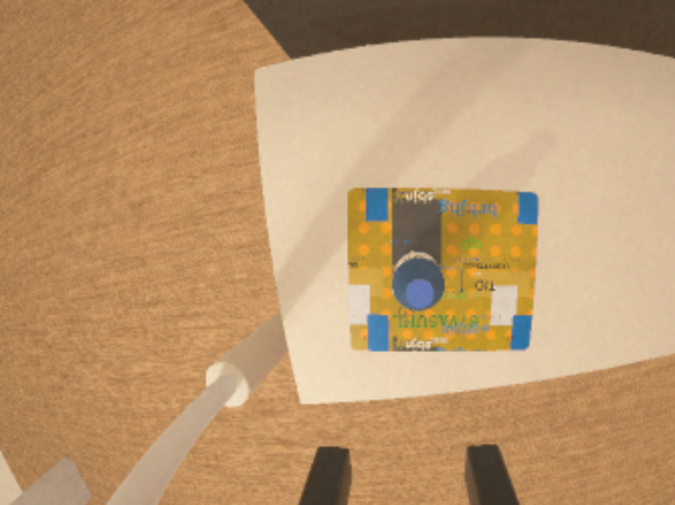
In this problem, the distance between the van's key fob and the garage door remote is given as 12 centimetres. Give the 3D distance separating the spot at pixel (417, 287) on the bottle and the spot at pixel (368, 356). 24 centimetres.
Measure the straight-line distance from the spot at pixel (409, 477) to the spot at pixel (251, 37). 218 centimetres.
